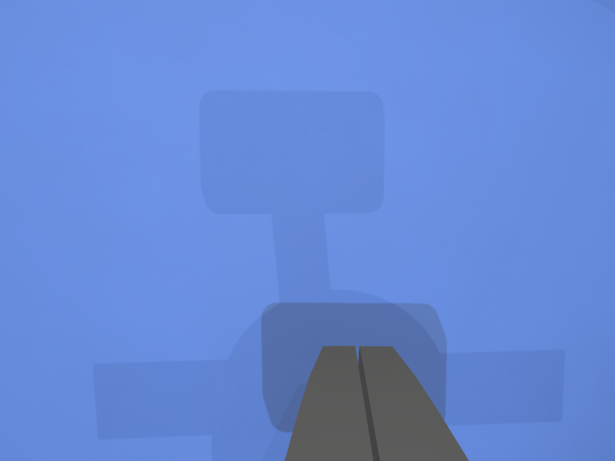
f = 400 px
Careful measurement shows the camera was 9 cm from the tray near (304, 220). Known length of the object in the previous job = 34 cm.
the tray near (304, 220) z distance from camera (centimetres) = 9
